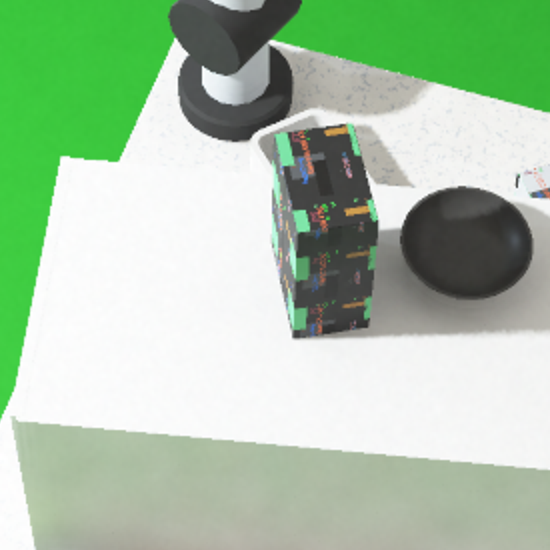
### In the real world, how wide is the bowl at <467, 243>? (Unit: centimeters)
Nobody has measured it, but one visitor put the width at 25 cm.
11 cm

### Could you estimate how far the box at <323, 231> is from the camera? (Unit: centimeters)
155 cm

